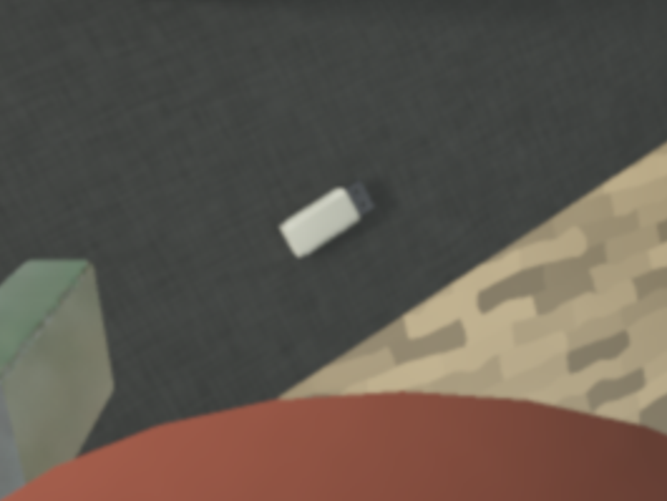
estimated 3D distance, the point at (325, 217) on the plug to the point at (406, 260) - 4.9 cm.
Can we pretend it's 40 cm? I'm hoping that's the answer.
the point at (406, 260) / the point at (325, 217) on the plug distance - 4.9 cm.
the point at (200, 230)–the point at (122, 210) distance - 3.1 cm.
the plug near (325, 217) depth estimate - 31.9 cm.
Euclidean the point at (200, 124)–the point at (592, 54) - 20.6 cm.
